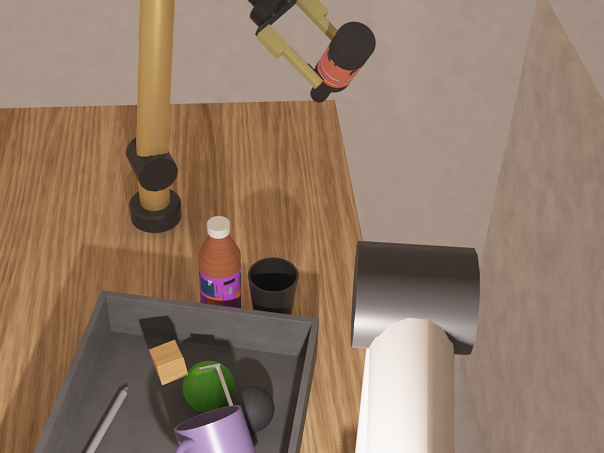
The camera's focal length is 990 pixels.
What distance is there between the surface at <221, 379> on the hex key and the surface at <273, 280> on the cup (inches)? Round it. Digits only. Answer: 8
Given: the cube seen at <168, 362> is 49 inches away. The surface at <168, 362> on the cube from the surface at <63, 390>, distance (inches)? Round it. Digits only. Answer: 5
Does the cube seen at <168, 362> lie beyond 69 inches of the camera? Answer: Nope
